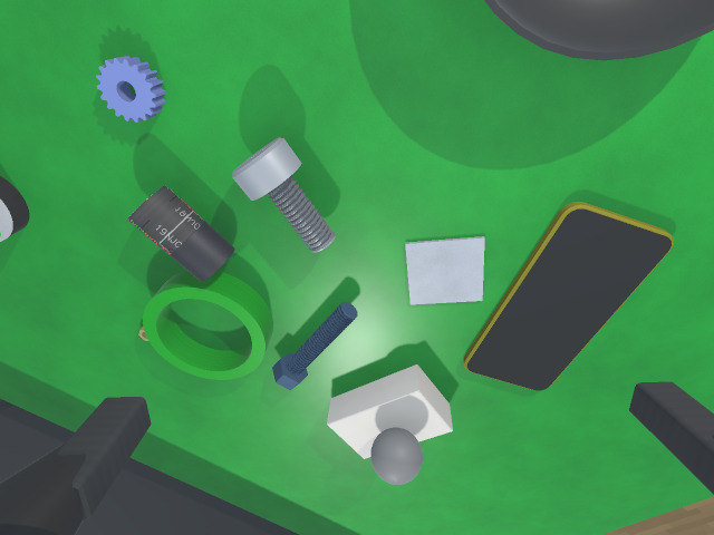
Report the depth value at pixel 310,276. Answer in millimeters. 300
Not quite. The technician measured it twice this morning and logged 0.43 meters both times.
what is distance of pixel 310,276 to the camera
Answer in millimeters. 430
